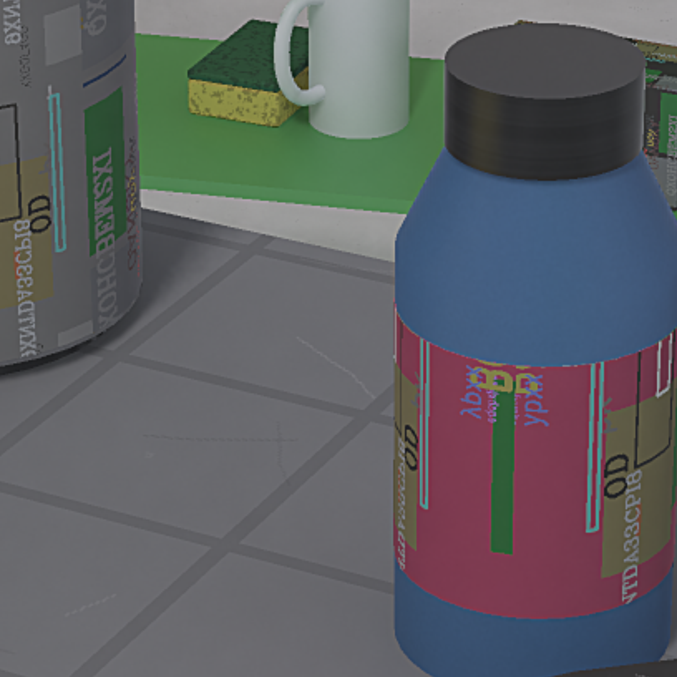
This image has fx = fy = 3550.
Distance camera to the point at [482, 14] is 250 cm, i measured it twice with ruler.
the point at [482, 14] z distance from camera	250 cm
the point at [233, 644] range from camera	43 cm
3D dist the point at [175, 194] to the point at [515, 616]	182 cm
